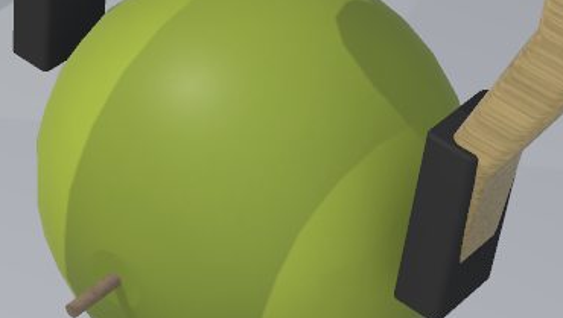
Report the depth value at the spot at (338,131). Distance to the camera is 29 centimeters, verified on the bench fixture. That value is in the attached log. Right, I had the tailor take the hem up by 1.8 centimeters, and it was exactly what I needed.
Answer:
29 centimeters
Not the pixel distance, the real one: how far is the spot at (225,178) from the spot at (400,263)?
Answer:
approximately 3 centimeters
